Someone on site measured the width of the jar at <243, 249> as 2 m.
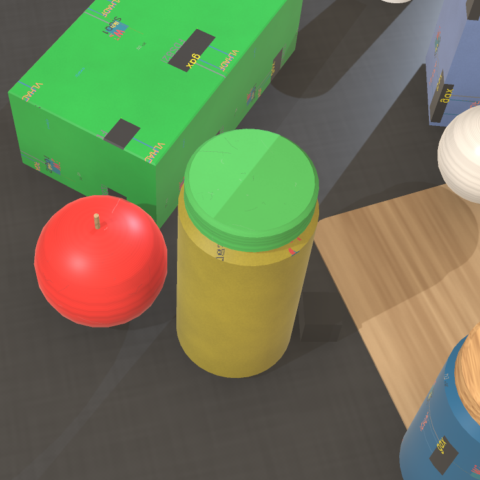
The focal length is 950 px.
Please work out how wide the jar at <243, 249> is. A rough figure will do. 2 m can't be right. It looks like about 2 inches.
